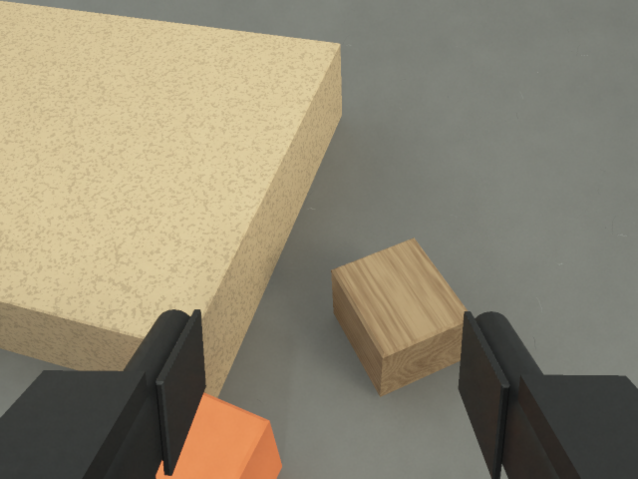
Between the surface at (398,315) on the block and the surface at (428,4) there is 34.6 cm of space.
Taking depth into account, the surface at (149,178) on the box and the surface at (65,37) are 16.1 cm apart.
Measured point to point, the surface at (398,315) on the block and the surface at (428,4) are 34.6 cm apart.
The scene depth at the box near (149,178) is 30.5 cm.
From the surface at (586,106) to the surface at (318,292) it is 24 cm.
